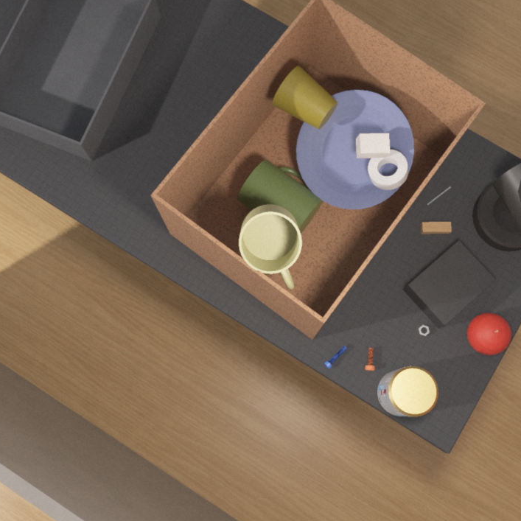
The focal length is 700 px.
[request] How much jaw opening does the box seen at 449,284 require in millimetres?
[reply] Approximately 87 millimetres.
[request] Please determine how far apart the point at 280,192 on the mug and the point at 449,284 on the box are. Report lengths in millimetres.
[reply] Approximately 311 millimetres.
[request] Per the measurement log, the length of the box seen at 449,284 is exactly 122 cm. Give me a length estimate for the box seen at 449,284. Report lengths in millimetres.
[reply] Roughly 122 millimetres. The 122 cm figure must have the wrong number or unit.
